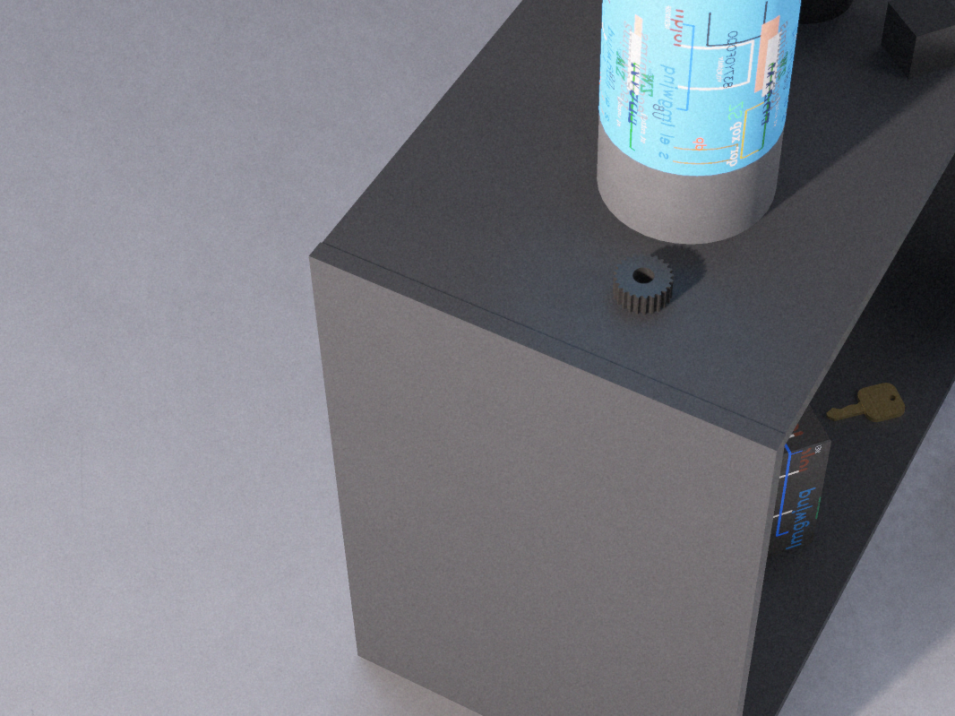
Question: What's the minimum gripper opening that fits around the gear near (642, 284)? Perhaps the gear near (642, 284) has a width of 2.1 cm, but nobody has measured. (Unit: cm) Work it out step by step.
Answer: Distance from the camera ≈ 82.1 cm
Edge pixels: (613, 284), (672, 284)
Size in pixels = 672 - 613 = 59 px
Focal length ≈ 2060 px
True size = distance from the camera × size in pixels / focal length = 82.1 × 59 / 2060 = 2.4 cm
